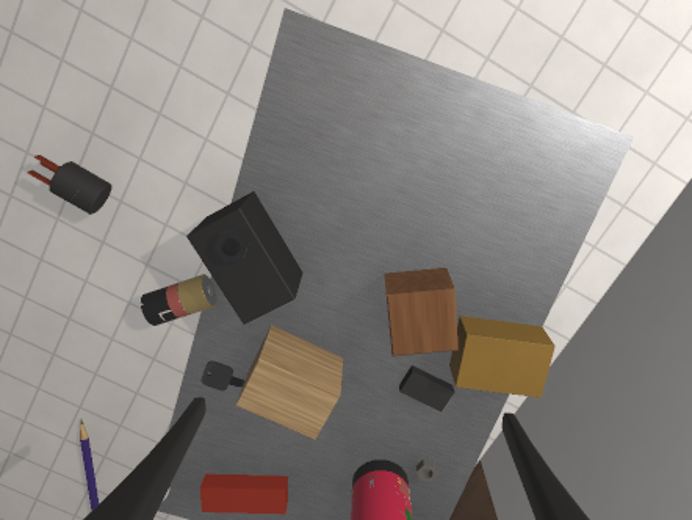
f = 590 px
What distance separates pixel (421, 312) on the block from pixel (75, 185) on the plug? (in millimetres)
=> 256 millimeters.
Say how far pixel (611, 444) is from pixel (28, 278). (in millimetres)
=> 788 millimeters.
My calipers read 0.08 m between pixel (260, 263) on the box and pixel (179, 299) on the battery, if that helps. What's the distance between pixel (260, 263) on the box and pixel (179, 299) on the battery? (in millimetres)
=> 80 millimeters.
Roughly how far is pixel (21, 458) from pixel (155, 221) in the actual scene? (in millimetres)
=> 244 millimeters.
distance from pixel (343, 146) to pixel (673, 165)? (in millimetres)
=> 230 millimeters.
